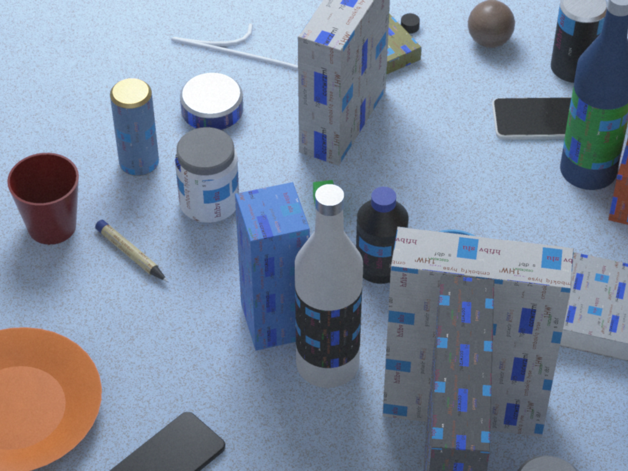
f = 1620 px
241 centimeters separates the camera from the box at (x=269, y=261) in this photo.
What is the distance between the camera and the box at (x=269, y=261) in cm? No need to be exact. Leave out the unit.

241

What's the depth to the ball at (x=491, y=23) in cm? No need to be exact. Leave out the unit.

296

